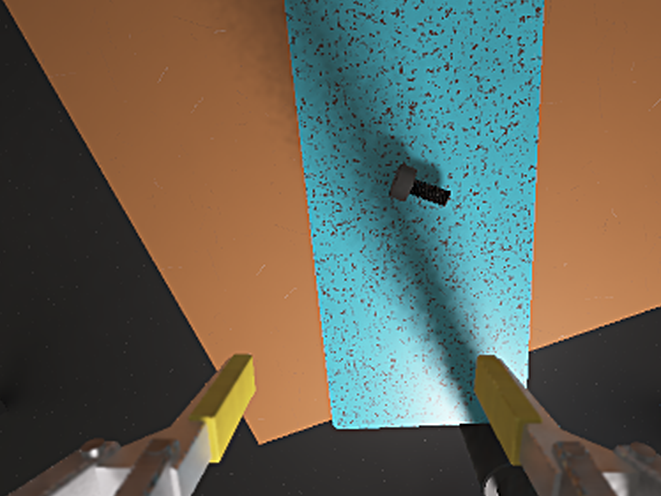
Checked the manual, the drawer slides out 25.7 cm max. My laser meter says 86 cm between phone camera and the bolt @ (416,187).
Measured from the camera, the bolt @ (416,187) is 86 cm away.
